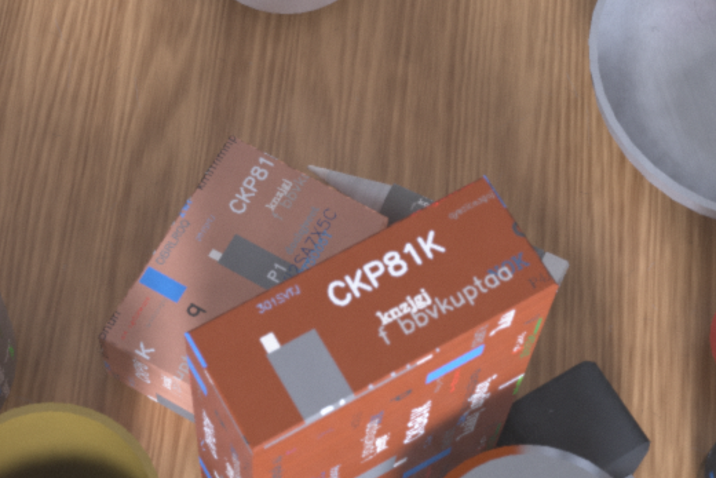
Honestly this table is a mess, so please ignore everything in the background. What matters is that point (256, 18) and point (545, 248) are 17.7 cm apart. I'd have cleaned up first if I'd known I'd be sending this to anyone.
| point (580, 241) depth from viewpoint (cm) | 84.9 |
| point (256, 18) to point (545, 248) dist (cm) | 17.7 |
